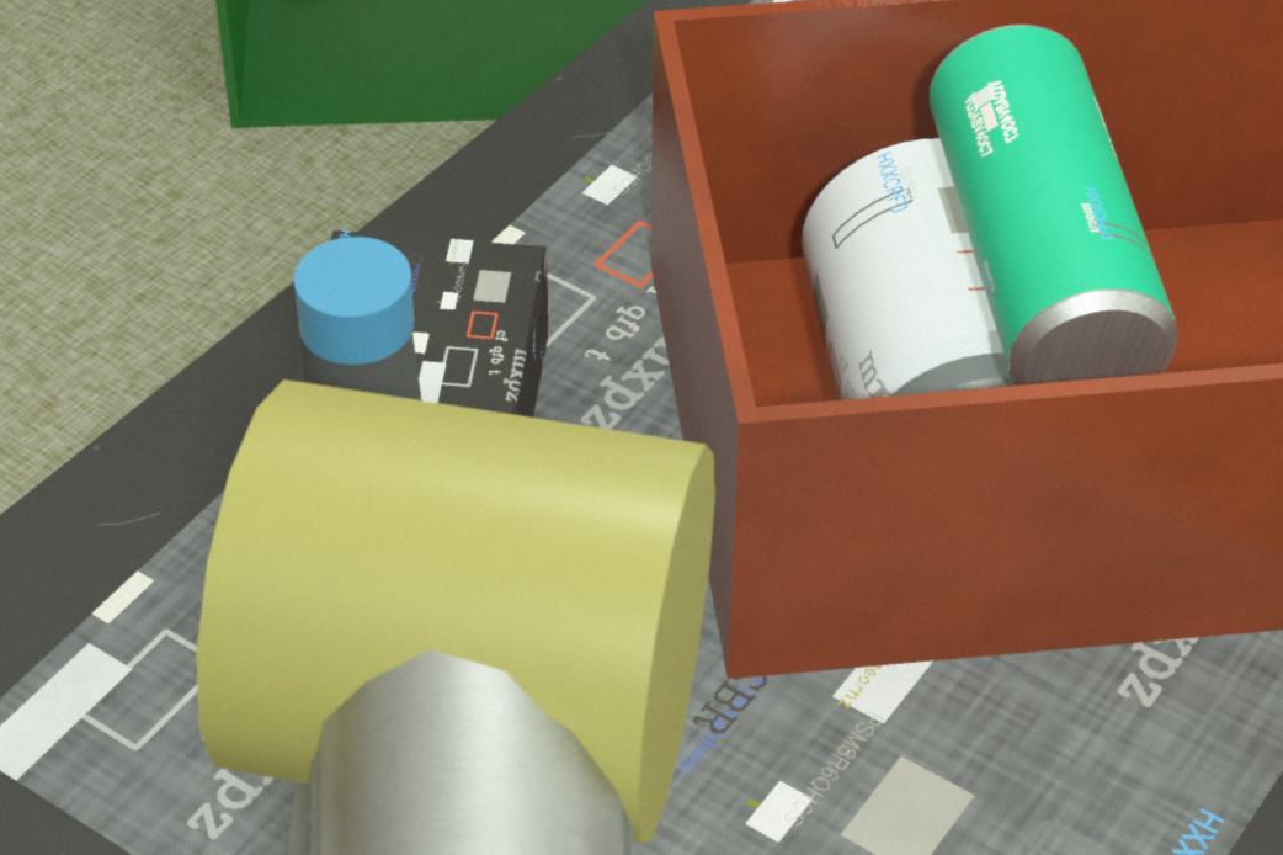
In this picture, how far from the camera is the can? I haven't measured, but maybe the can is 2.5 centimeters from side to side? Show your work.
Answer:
Actual span ≈ 5.2 cm
Endpoints: (967, 233), (1126, 186)
Span in the image = √((1126 − 967)² + (233 − 186)²) = 166 px
Focal length ≈ 2830 px
Distance = focal length × actual span / span in the image = 2830 × 5.2 / 166 = 88.7 cm
